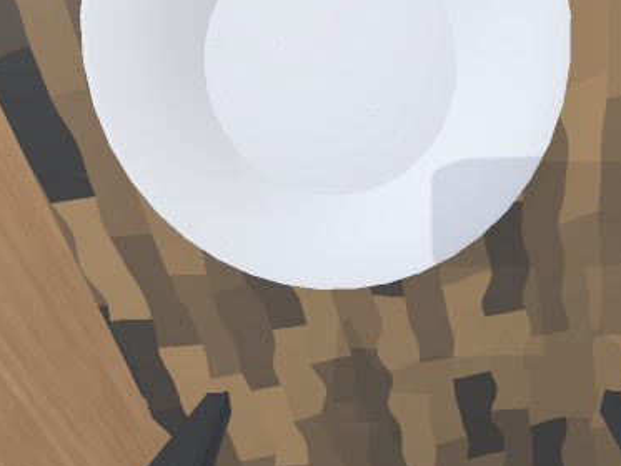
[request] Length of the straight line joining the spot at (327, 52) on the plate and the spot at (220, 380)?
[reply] about 16.2 cm
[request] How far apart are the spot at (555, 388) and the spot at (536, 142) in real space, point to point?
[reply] about 13.6 cm
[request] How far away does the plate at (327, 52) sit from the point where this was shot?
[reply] about 18.1 cm
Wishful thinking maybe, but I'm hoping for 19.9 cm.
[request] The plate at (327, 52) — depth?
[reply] about 18.1 cm
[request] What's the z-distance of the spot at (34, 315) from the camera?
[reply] about 24.4 cm
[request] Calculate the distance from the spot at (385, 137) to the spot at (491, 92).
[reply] about 4.2 cm
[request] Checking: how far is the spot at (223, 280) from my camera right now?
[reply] about 22.8 cm
